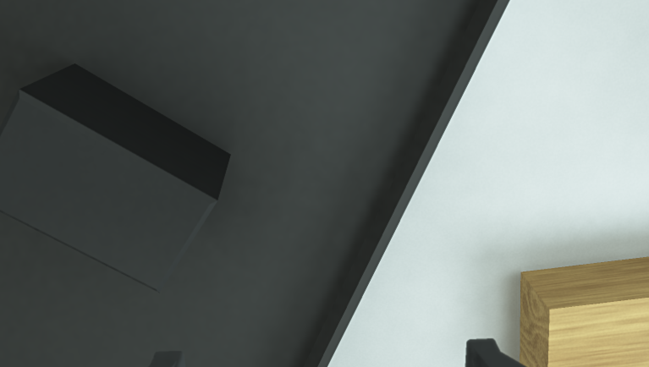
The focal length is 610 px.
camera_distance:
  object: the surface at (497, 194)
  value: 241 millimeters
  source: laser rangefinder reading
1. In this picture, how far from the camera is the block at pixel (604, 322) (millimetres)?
229
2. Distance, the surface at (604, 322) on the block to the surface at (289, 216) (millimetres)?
125
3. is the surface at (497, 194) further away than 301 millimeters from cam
no
